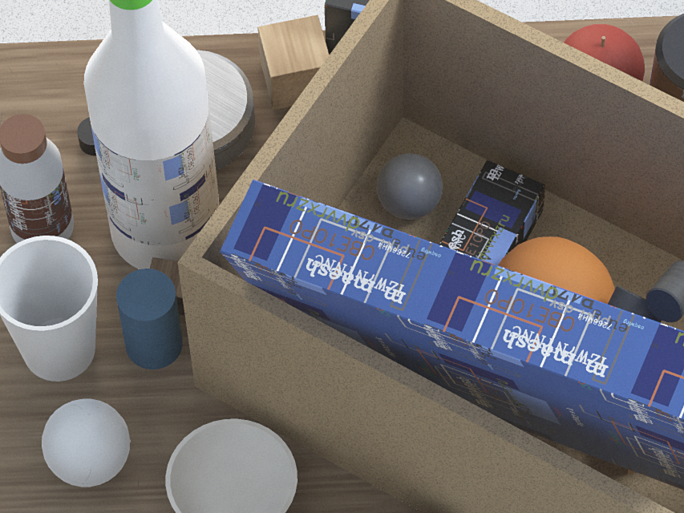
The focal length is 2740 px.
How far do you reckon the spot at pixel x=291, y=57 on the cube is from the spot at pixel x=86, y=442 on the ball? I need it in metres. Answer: 0.32
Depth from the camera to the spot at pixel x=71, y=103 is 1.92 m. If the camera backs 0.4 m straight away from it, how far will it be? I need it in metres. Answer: 2.32
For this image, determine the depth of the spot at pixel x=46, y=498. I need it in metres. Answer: 1.77
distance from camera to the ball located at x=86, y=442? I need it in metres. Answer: 1.73
